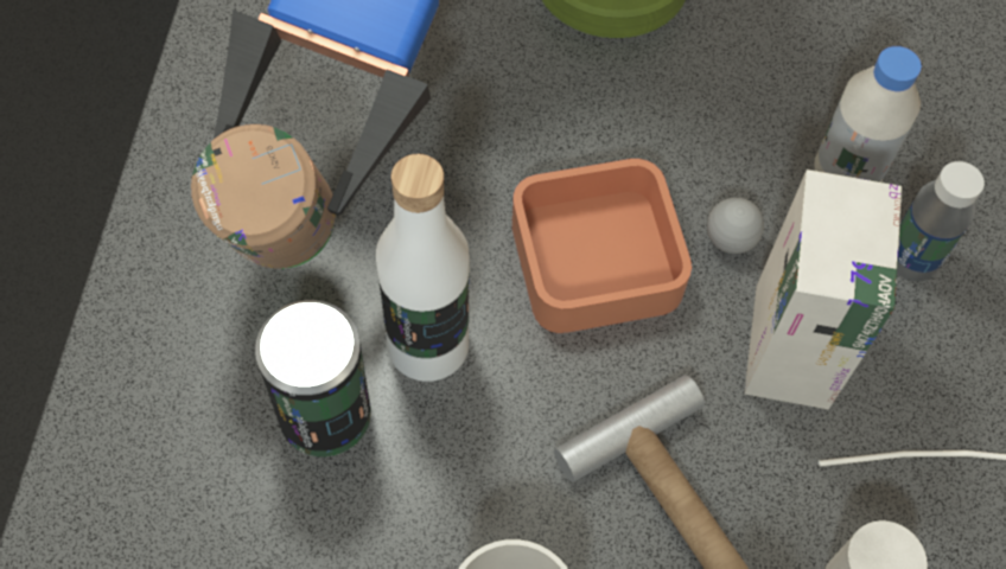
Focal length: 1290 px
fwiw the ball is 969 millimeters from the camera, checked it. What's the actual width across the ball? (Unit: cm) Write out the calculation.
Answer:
Depth: about 96.9 cm (your figure)
Edge pixels: (707, 225), (763, 225)
Size in the image = 763 - 707 = 56 px
Actual size = depth * size in the image / focal length = 96.9 * 56 / 1290 = 4.2 cm
